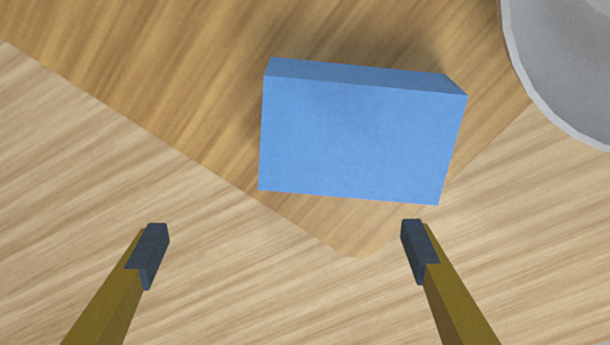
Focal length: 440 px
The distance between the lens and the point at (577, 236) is 26.9 cm.
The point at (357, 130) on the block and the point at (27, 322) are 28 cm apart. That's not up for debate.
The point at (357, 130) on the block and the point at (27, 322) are 28 cm apart.
